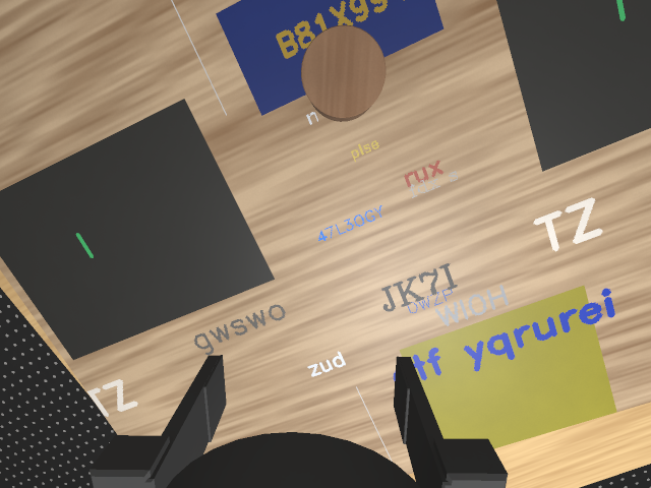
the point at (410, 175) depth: 0.186 metres
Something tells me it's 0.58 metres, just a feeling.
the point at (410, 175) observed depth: 0.186 metres
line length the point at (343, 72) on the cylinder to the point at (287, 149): 0.051 metres
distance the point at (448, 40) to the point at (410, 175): 0.066 metres
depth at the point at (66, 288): 0.211 metres
